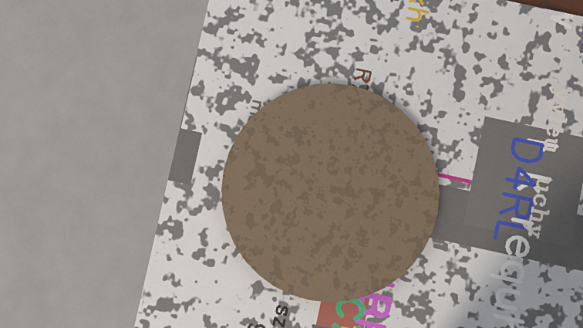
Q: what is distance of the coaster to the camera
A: 64.3 centimetres
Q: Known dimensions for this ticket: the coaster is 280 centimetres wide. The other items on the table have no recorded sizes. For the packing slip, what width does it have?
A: It looks closer to 8.7 centimetres, so I'd double-check that 280 centimetres.
